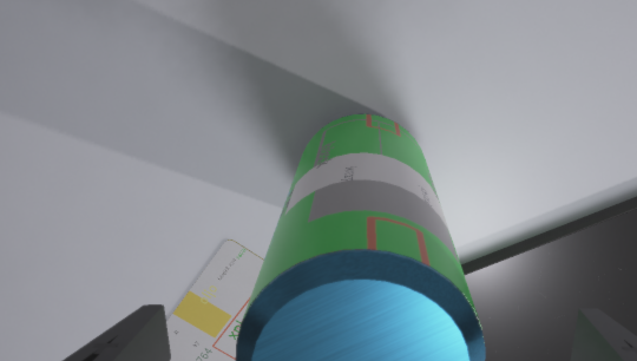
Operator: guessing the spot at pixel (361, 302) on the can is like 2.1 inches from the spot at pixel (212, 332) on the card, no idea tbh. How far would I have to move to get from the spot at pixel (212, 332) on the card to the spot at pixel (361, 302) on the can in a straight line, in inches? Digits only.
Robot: 7
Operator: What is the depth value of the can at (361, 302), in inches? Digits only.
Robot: 4.4
